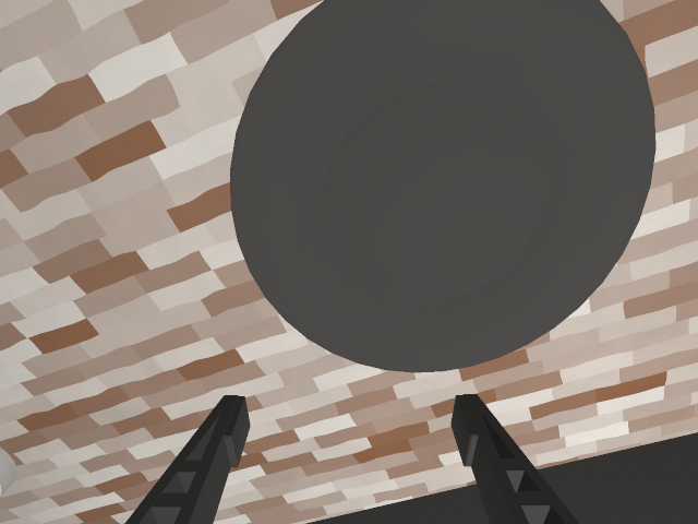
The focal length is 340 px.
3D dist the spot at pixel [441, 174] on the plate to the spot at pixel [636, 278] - 16.8 cm
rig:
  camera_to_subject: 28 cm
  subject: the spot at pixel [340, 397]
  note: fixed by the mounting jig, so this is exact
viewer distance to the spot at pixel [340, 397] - 28 cm
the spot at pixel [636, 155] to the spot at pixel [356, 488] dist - 34.7 cm
